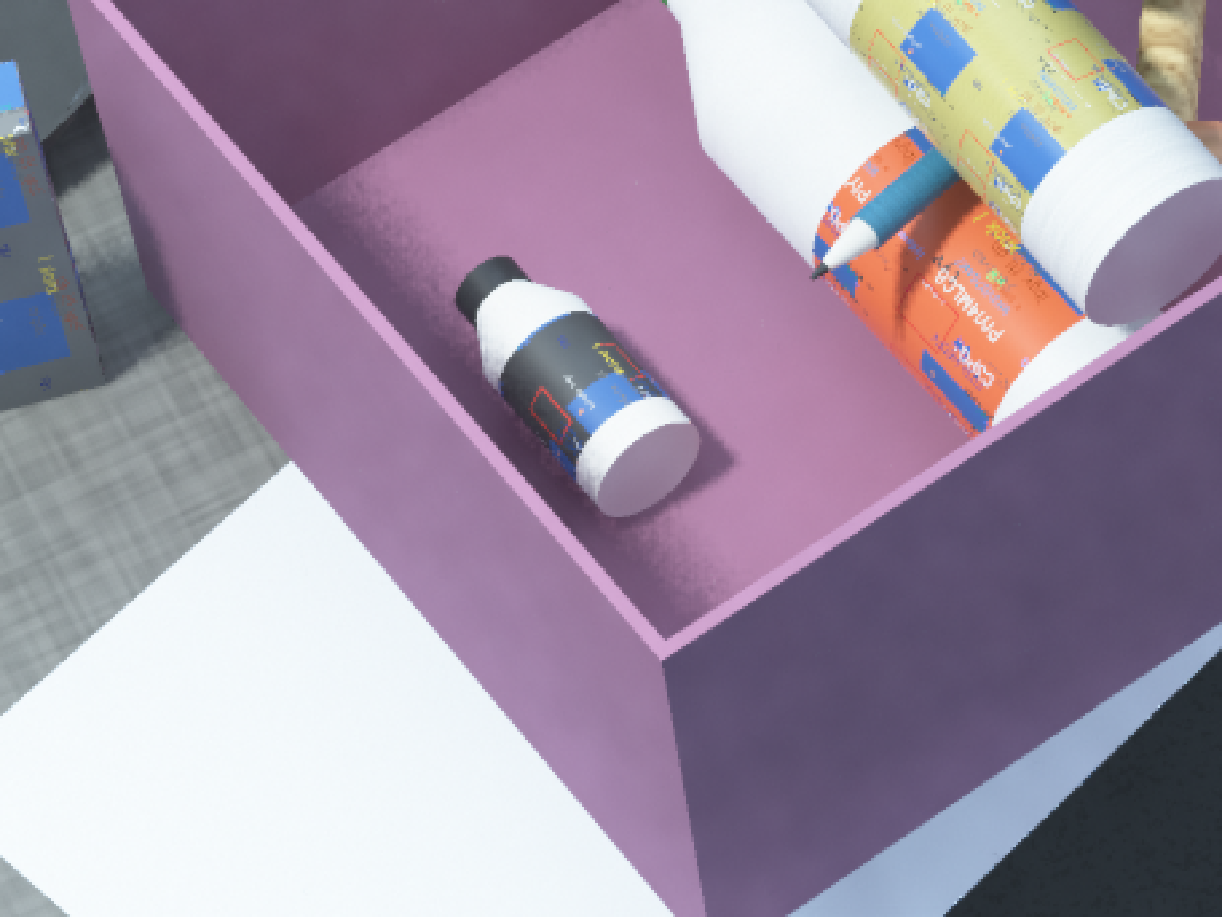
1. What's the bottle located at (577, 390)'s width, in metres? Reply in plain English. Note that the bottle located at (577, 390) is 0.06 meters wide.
0.06 meters
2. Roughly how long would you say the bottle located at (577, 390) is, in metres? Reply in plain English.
It's 0.15 meters long.
